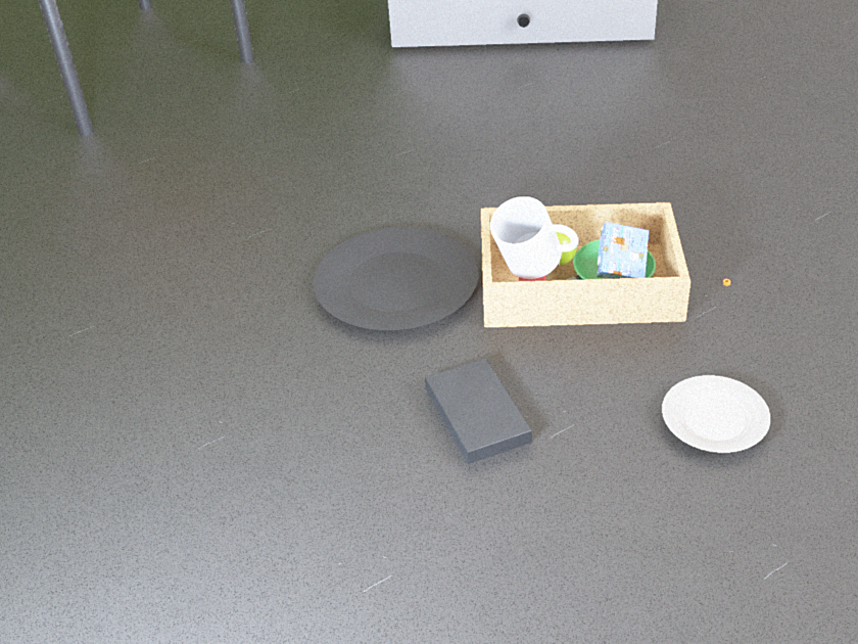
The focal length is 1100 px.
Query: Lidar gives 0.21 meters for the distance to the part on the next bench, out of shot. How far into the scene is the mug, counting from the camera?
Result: 1.67 meters
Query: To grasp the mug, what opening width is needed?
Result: 0.12 meters
